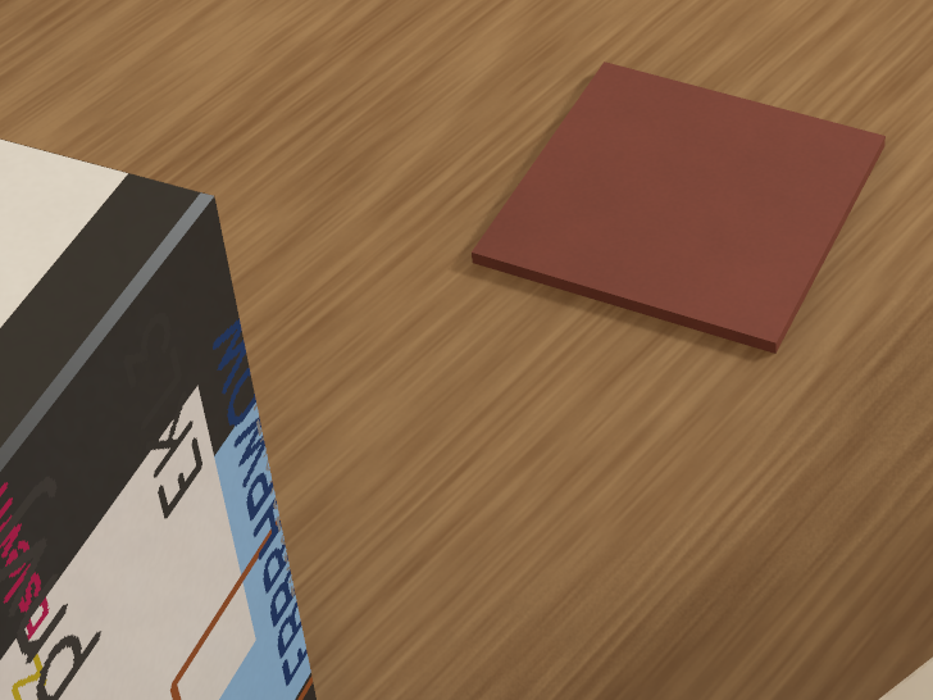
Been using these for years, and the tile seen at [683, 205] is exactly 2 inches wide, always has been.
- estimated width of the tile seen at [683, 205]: 2 inches.
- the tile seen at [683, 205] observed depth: 14 inches.
